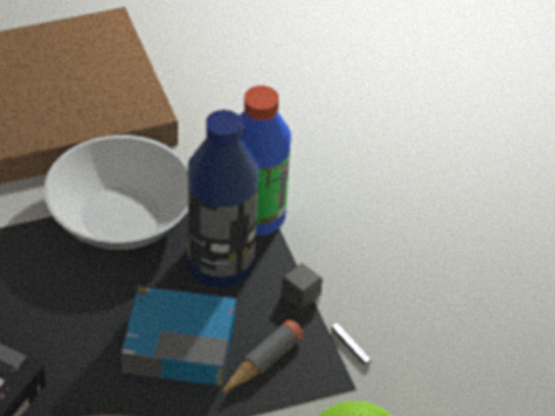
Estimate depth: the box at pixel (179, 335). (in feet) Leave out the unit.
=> 4.3
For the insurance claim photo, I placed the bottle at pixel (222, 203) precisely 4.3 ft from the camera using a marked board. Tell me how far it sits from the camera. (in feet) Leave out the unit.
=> 4.3
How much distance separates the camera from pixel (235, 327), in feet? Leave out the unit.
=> 4.4
